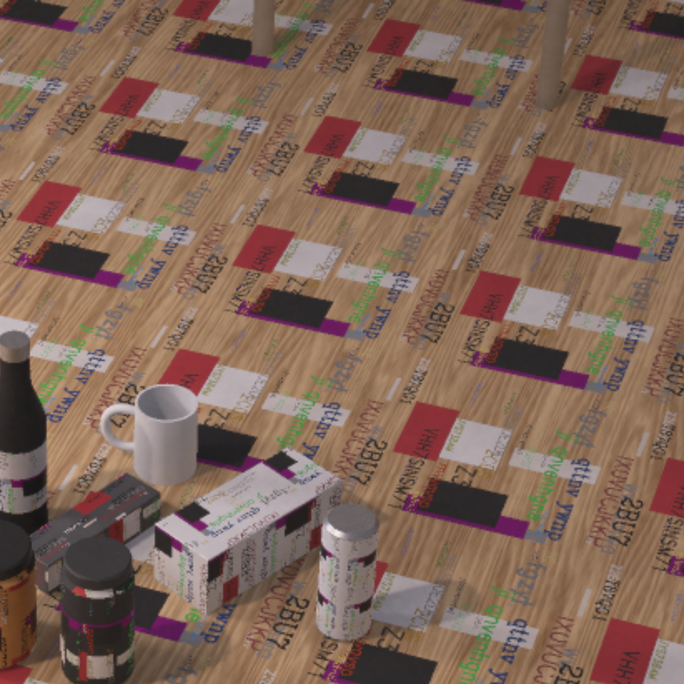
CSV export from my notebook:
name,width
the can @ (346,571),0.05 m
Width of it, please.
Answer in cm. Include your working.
Actual span ≈ 5.0 cm, as given
There's nothing to calculate: the width is 5.0 cm.
